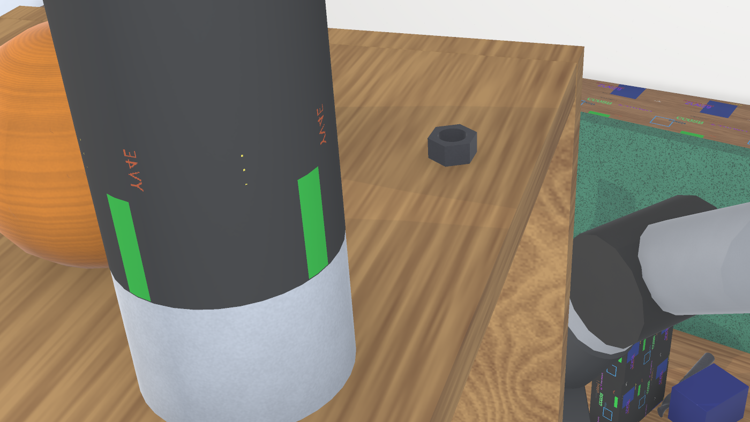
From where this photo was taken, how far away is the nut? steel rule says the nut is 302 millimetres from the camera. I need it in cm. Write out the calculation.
Depth = 30.2 cm (given)
No estimate is needed, so the answer is 30.2 cm.
